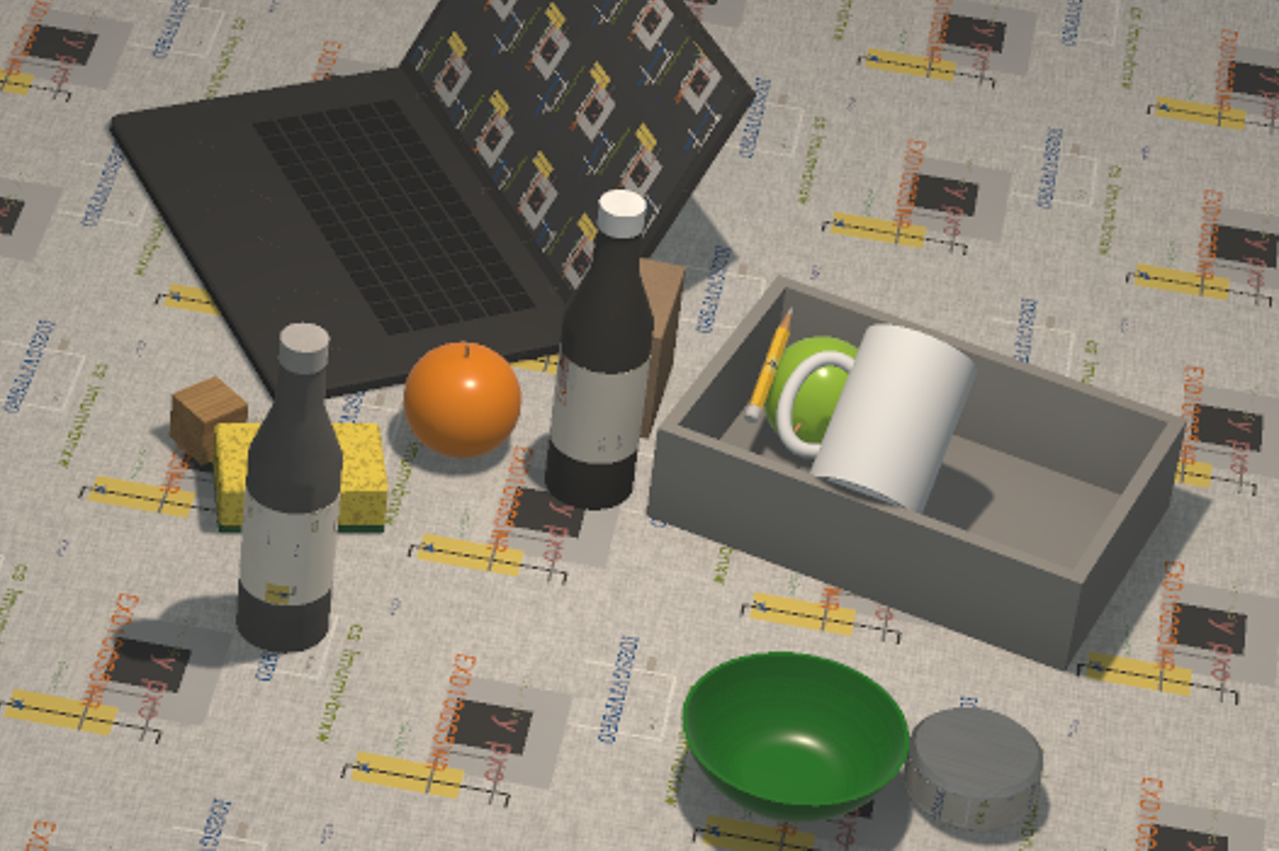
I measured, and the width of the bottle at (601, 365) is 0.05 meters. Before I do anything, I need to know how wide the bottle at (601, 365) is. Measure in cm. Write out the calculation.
Real size ≈ 5.0 cm, as given
There's nothing to calculate: the width is 5.0 cm.
